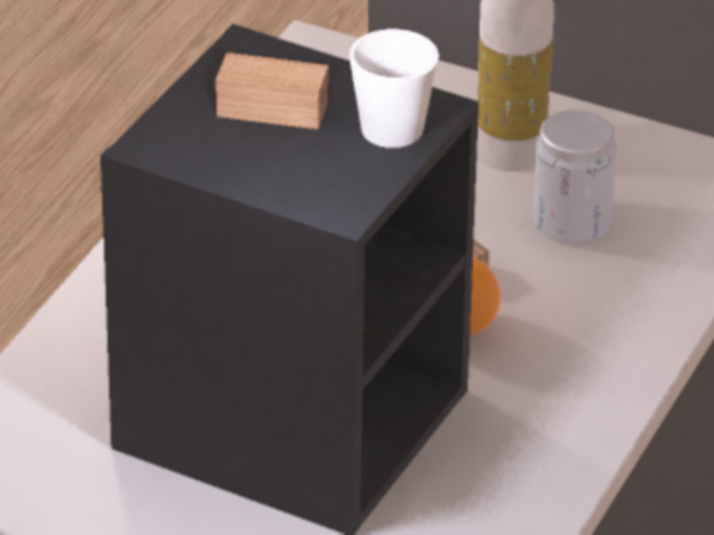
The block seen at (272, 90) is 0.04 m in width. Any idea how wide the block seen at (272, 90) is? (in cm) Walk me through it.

Real span ≈ 4.0 cm (given)
There's nothing to calculate: the width is 4.0 cm.
